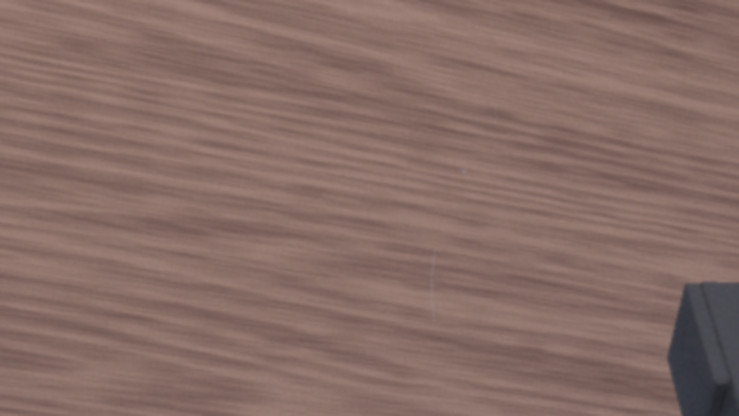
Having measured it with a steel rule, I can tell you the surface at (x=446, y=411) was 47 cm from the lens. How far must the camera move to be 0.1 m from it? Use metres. 0.37 m
